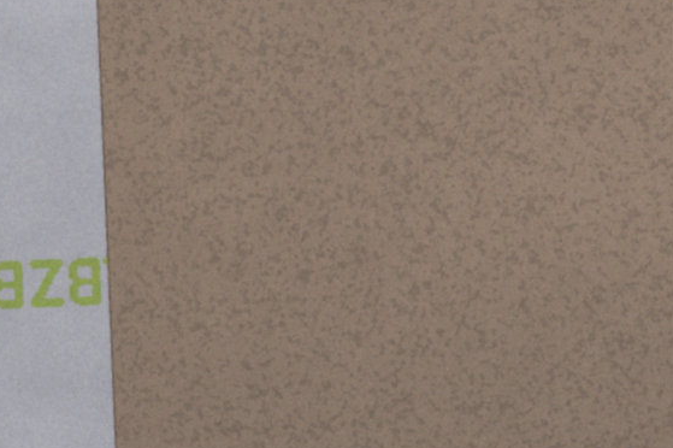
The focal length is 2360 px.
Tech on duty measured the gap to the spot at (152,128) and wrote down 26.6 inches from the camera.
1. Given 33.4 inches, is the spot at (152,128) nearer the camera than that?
yes
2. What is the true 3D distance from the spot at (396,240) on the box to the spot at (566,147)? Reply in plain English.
A straight line from the spot at (396,240) on the box to the spot at (566,147) would be 2.2 inches long.
